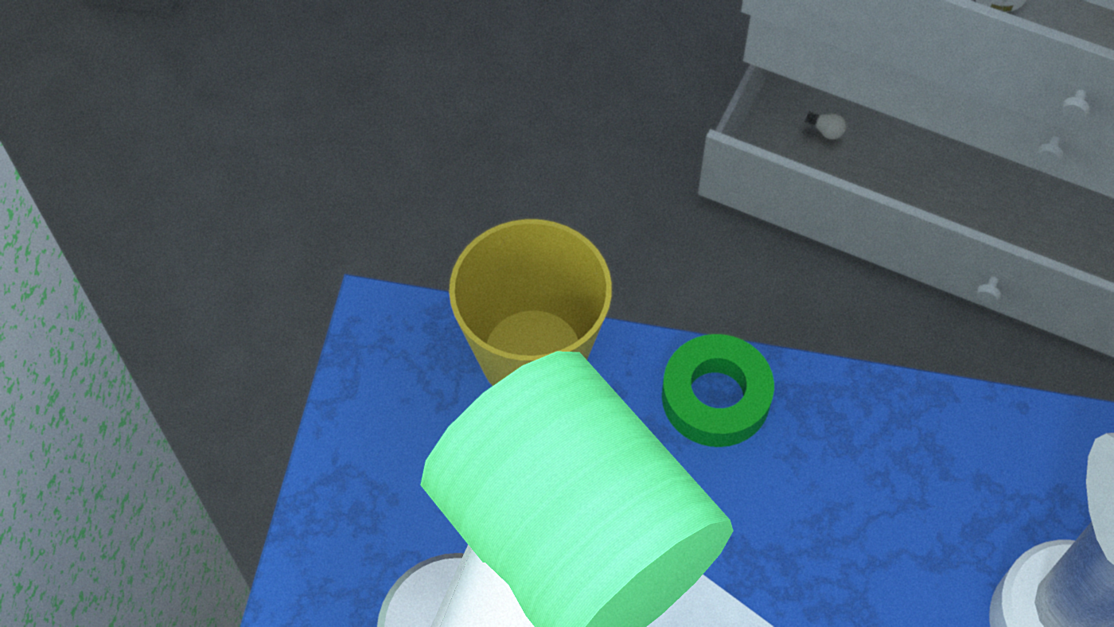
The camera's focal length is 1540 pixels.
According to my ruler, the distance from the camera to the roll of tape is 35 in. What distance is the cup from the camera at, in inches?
35.7 in

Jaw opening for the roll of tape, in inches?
2.4 in

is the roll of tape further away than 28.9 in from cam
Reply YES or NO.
YES

